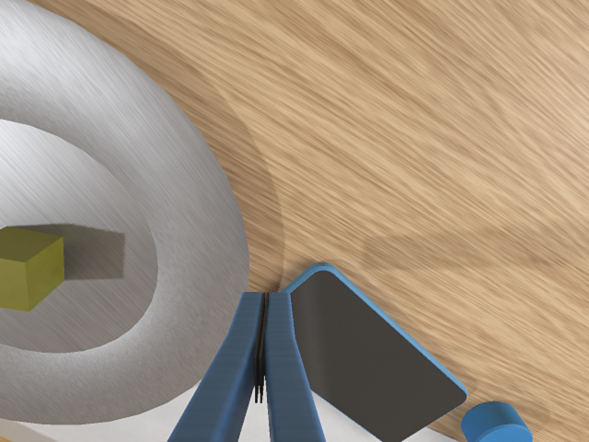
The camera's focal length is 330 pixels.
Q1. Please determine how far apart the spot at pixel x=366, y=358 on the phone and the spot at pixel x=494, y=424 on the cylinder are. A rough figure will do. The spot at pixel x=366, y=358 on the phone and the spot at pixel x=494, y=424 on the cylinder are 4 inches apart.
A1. Based on your figure, 4 inches.

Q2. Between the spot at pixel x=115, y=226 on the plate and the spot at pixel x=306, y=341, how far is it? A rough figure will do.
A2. 5 inches

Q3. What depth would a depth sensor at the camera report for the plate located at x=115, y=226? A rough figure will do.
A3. The depth is 7 inches.

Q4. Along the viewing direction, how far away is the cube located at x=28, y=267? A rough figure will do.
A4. The camera is 6 inches from the cube located at x=28, y=267.

